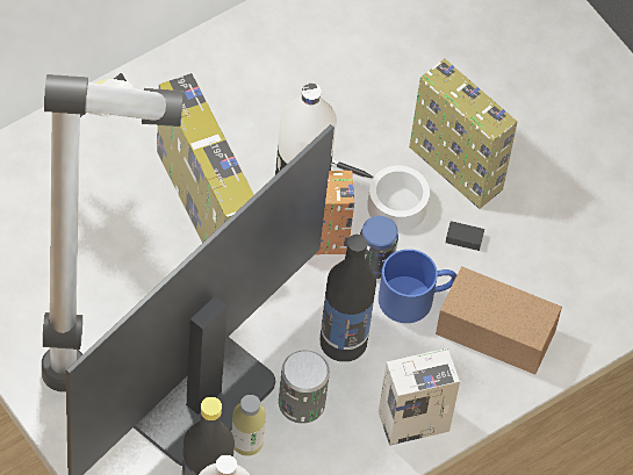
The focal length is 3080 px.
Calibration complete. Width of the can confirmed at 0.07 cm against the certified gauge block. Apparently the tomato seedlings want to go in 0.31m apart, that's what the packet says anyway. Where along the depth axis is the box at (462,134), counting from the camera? 4.89m.
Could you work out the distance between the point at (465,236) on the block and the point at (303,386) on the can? Around 0.43m.
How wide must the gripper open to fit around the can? 0.07 cm can't be right. It looks like about 0.07m.
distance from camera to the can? Estimated at 4.71m.
